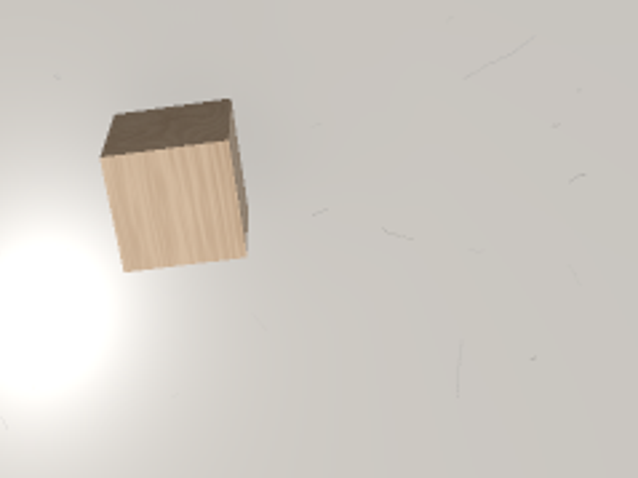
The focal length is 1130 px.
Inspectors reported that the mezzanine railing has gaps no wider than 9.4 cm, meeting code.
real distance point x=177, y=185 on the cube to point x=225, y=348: 5.8 cm
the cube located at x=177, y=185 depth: 21.9 cm
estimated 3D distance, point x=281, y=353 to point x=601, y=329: 7.3 cm
